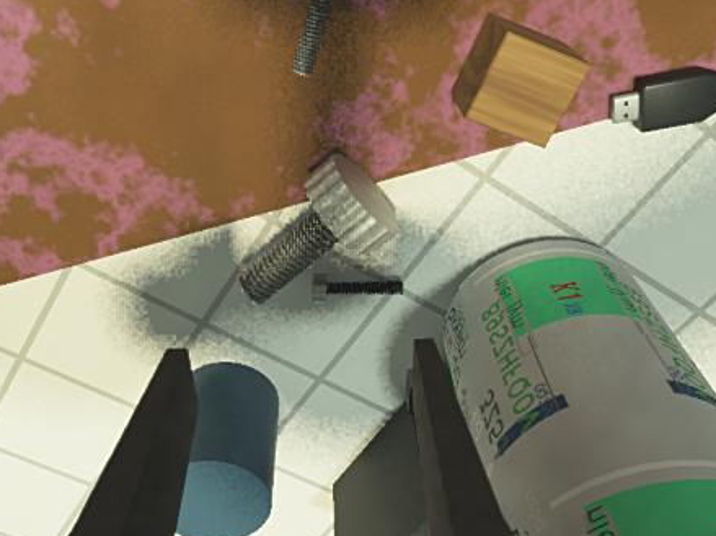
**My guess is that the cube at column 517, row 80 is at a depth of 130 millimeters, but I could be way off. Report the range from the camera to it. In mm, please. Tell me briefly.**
175 millimeters, roughly.

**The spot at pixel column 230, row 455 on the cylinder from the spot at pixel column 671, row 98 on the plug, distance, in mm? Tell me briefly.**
approx 162 millimeters

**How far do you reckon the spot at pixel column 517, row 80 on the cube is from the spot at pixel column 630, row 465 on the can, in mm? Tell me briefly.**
Straight line: 92 millimeters.

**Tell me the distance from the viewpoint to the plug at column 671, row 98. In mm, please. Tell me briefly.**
Around 196 millimeters.

